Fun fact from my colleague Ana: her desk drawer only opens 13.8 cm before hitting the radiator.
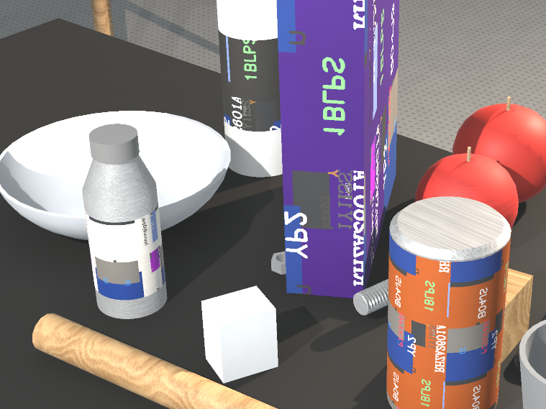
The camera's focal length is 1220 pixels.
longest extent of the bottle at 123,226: 12.9 cm
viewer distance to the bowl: 95.6 cm
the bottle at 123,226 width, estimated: 4.6 cm
